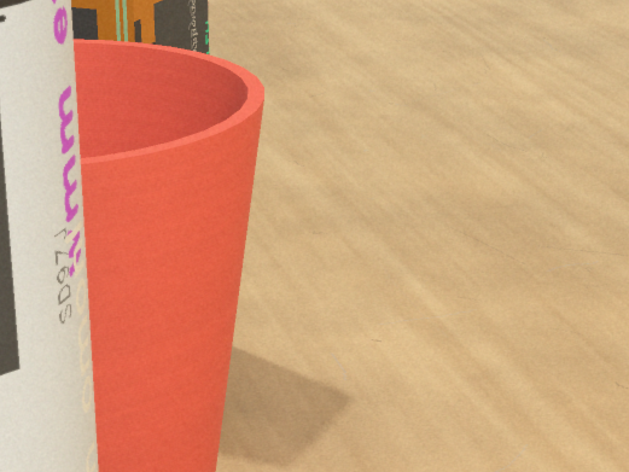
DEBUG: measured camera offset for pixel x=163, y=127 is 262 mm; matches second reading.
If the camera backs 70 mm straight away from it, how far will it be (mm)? 332 mm
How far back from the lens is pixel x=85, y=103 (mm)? 266 mm
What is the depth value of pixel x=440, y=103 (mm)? 498 mm
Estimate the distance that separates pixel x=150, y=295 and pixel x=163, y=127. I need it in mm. 49 mm
